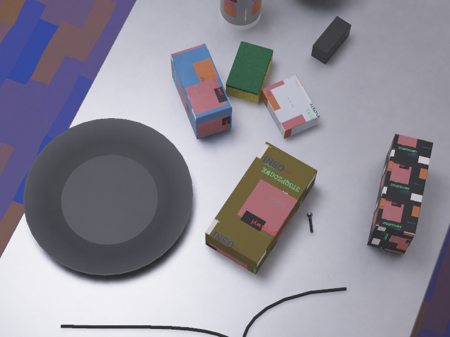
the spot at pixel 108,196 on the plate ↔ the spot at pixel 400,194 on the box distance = 0.45m
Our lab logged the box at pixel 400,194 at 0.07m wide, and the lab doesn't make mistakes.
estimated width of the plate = 0.28m
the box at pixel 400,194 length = 0.19m
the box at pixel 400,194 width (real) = 0.07m
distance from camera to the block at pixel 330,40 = 1.75m
